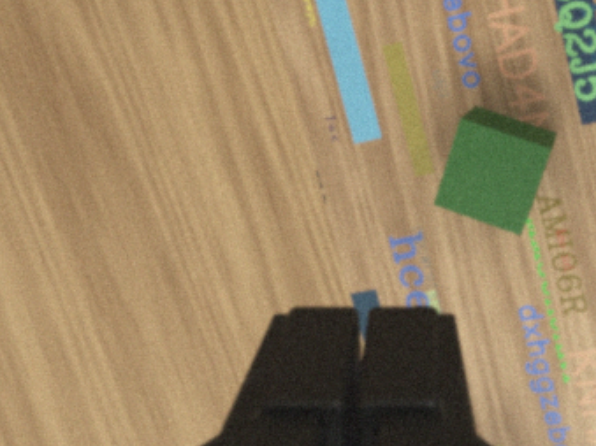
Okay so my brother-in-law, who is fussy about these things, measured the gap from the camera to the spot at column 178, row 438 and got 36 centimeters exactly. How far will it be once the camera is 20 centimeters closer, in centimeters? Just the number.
16
